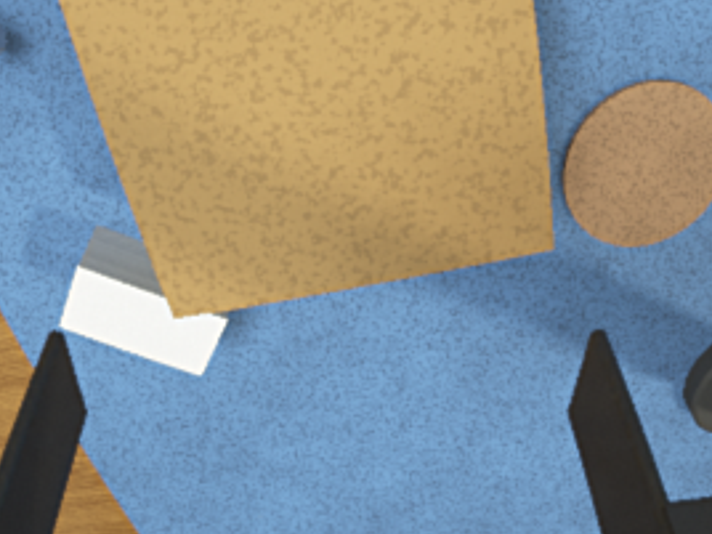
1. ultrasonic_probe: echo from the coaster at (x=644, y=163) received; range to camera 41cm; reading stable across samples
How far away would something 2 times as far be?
82cm.
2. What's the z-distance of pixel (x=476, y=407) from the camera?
51.1cm.
